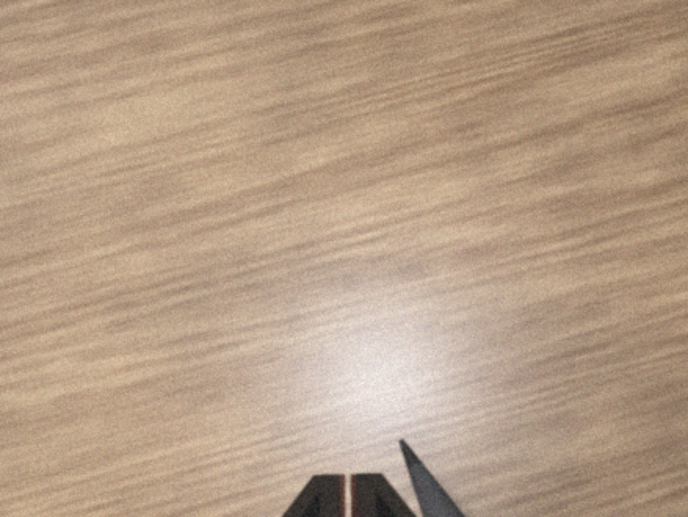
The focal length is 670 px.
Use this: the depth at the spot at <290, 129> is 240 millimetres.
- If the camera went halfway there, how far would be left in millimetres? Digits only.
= 120
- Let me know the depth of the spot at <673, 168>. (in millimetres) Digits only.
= 236
